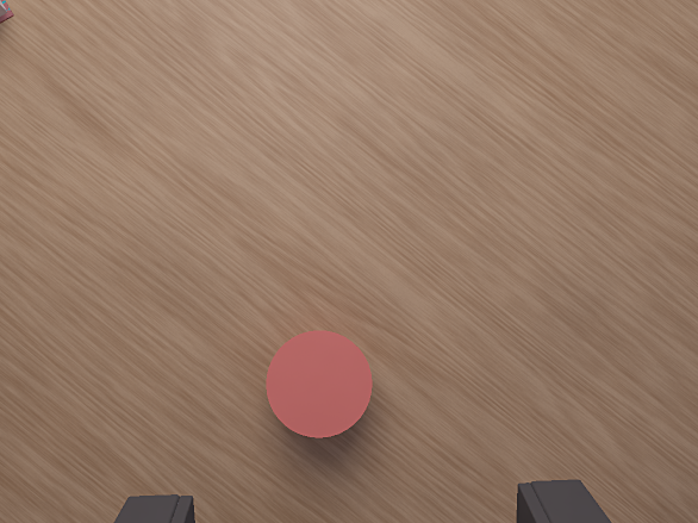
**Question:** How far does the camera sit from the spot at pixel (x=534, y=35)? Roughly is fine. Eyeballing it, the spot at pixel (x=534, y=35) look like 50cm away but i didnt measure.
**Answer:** 31cm.

